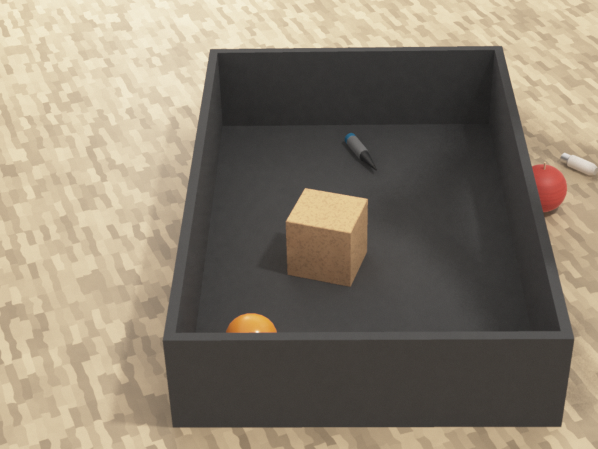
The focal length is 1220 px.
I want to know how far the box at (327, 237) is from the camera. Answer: ~1401 millimeters
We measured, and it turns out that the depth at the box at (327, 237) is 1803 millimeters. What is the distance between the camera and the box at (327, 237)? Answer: 1803 millimeters
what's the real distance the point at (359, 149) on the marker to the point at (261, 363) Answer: ~664 millimeters
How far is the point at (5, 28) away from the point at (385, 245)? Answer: ~1091 millimeters
